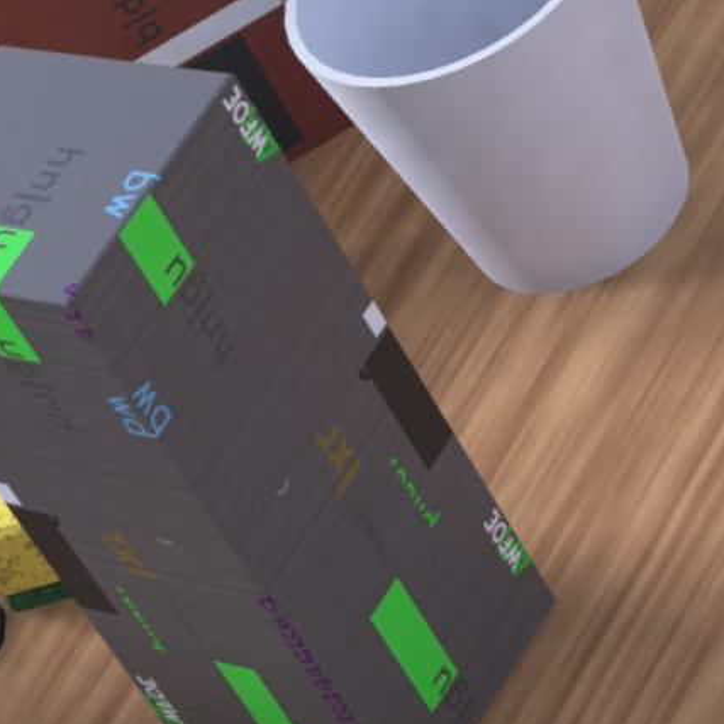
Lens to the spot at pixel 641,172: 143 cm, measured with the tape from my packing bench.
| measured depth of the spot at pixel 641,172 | 143 cm |
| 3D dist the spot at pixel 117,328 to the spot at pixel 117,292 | 1 cm |
